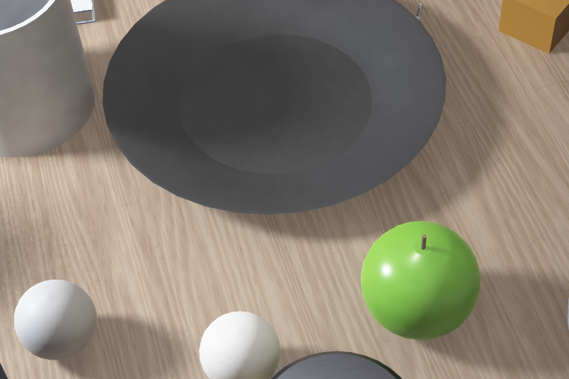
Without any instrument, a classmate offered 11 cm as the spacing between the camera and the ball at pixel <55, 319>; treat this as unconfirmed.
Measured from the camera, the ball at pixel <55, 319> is 59 cm away.
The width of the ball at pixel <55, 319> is 4 cm.
